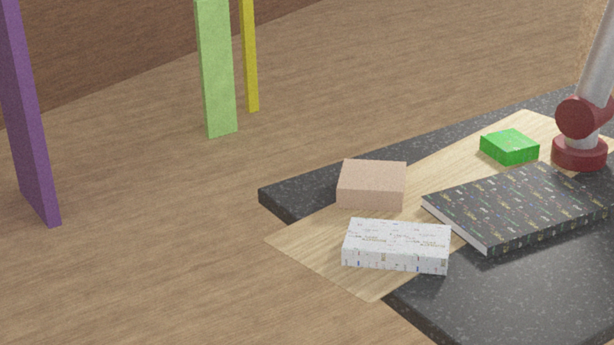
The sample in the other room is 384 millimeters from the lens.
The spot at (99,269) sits 2488 millimeters from the camera.
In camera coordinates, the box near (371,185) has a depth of 1234 millimeters.
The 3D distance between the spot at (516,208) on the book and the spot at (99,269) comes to 1609 millimeters.
